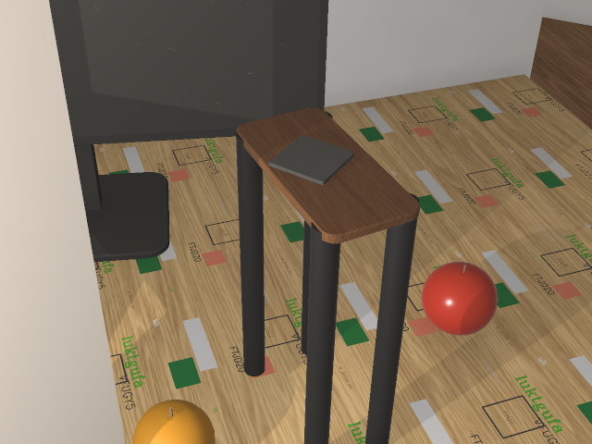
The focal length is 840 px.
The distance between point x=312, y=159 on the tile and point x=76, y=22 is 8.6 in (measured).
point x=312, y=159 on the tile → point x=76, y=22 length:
8.6 in
